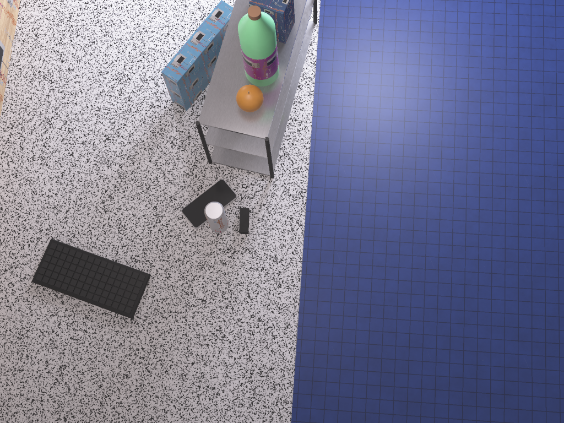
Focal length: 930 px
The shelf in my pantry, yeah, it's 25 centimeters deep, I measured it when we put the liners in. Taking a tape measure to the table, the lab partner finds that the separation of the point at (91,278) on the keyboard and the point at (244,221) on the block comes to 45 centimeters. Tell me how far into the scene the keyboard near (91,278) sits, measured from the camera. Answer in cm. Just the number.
258
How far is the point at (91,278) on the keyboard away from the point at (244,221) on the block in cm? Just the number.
45
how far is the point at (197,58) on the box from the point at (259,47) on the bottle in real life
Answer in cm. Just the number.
40
